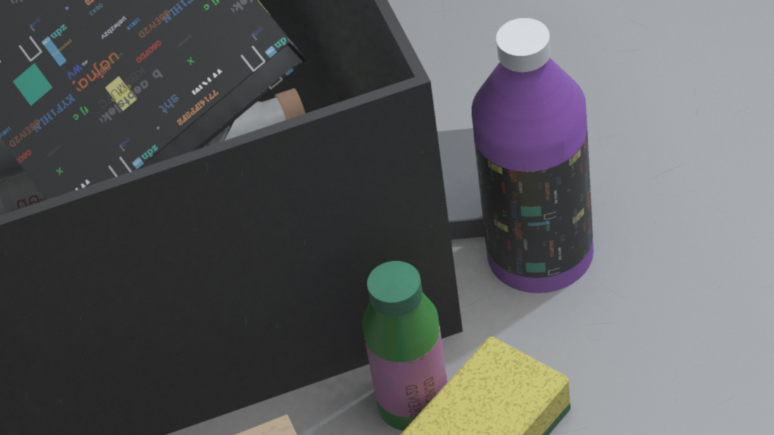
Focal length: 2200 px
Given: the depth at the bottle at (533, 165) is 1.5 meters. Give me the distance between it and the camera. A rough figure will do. The range from the camera to the bottle at (533, 165) is 1.5 meters.
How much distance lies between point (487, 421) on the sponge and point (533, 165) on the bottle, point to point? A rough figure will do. The segment joining point (487, 421) on the sponge and point (533, 165) on the bottle has a length of 0.2 meters.
